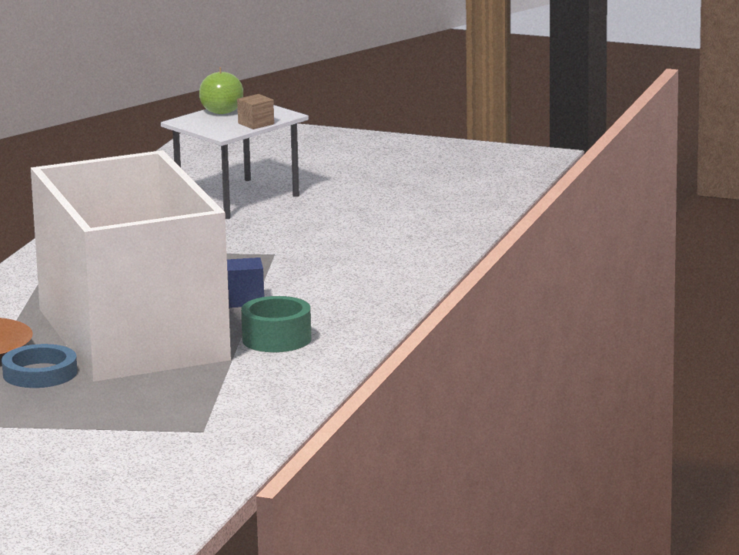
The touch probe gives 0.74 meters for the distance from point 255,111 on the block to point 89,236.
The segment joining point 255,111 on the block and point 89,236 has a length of 0.74 meters.
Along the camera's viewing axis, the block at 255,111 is 4.75 meters out.
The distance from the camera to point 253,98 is 4.77 meters.
